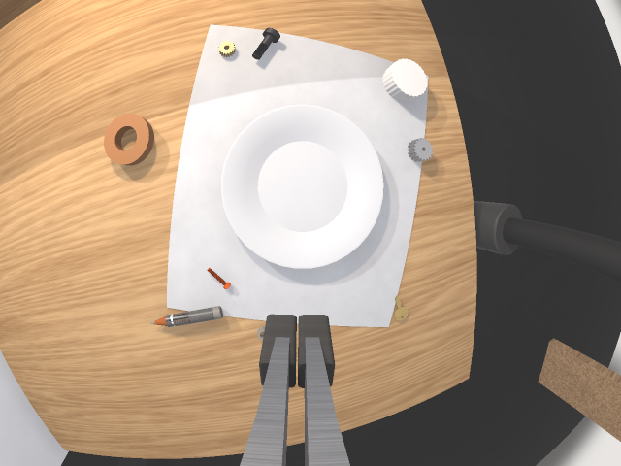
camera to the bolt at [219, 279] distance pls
33.8 centimetres
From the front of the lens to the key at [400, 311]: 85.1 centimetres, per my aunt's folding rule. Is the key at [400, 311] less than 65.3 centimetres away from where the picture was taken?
nope
